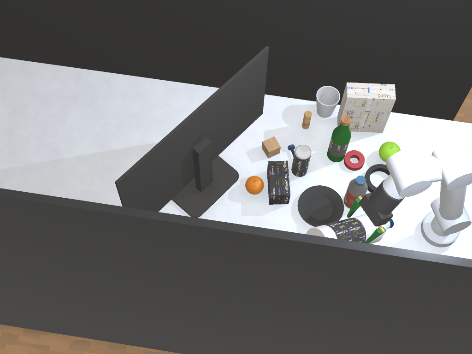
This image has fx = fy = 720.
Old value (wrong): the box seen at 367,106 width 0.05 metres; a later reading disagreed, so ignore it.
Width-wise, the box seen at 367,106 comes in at 0.17 metres.
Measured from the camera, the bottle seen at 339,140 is 2.29 metres away.
